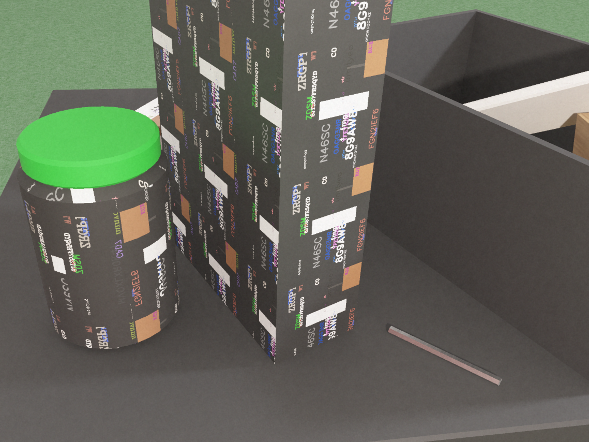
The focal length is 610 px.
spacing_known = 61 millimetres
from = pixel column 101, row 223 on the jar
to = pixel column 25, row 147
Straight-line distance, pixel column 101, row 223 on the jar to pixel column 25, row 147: 61 millimetres.
